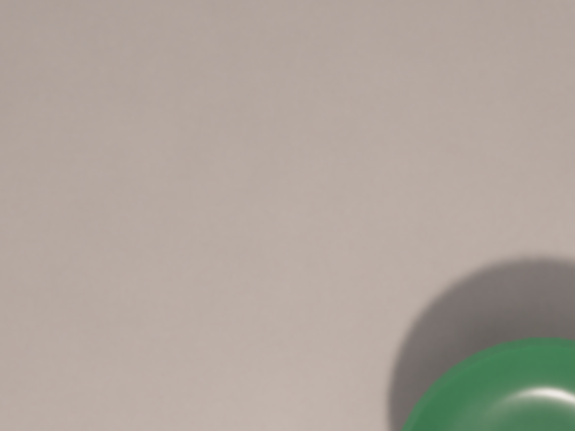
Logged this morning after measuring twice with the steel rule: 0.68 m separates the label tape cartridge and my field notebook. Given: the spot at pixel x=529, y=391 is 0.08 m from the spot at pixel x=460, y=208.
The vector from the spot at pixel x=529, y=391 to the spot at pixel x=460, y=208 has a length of 0.08 m.
